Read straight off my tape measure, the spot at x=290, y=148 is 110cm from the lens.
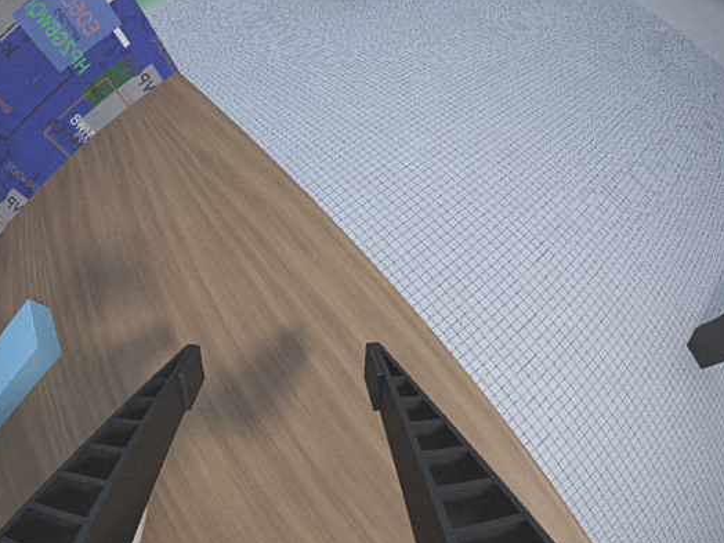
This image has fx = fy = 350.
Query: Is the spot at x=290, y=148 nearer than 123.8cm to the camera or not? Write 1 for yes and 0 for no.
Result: 1
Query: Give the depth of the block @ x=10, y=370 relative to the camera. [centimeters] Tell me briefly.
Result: 14.2cm from the camera.
